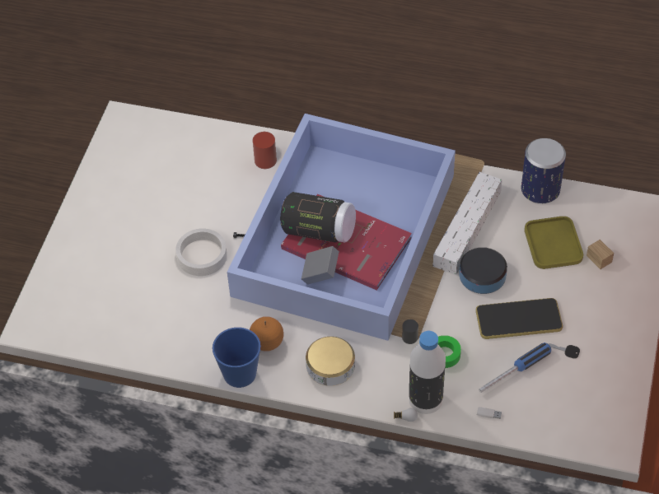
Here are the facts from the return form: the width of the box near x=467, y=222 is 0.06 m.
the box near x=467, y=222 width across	0.06 m
